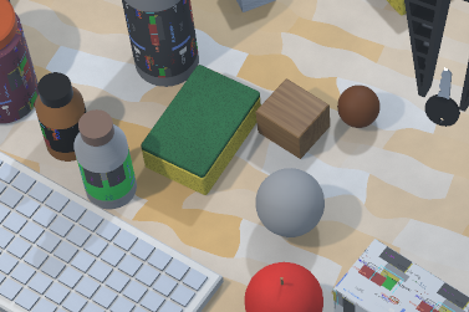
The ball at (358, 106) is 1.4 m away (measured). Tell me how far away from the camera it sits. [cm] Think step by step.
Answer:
Depth ≈ 140.0 cm (given)
Answer: 140.0 cm
